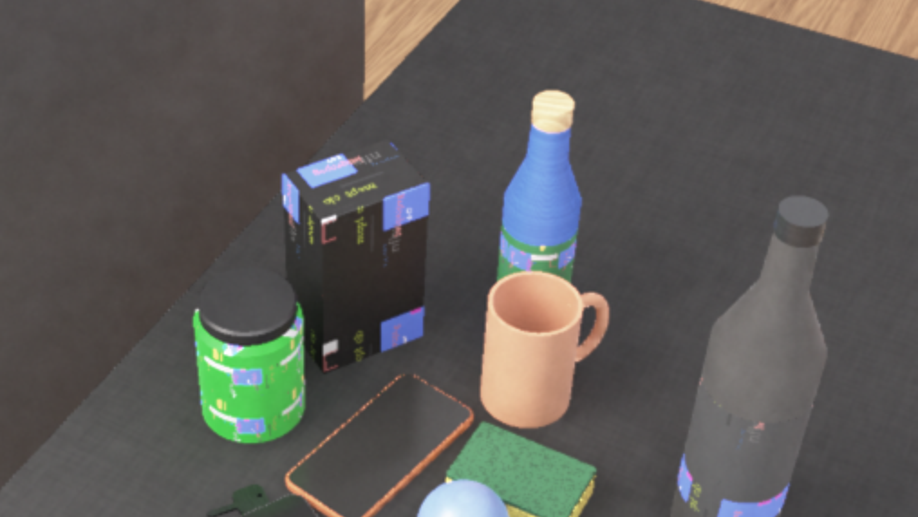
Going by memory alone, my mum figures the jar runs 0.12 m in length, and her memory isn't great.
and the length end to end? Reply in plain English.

The longest visible dimension of the jar is 0.138 m.

